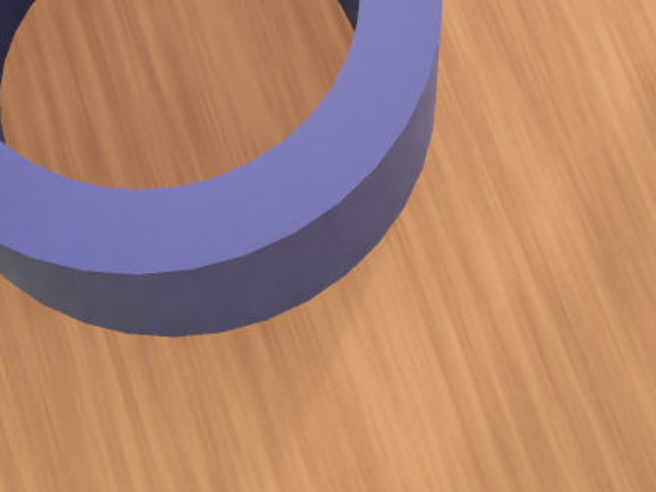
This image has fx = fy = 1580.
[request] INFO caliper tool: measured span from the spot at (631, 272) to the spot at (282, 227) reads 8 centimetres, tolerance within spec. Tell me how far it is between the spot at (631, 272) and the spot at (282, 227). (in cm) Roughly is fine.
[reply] 8 centimetres
